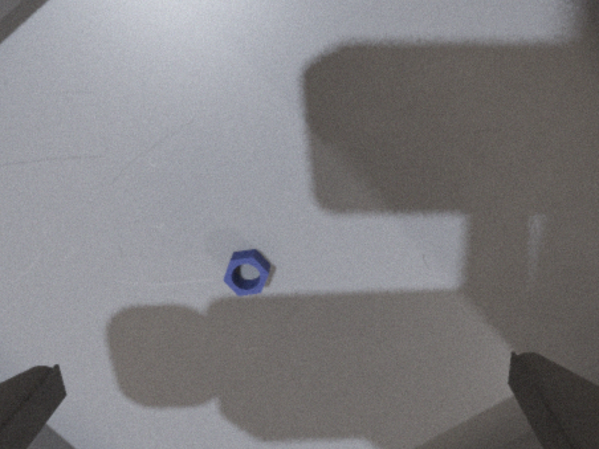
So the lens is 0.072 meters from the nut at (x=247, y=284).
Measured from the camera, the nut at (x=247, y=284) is 0.072 meters away.
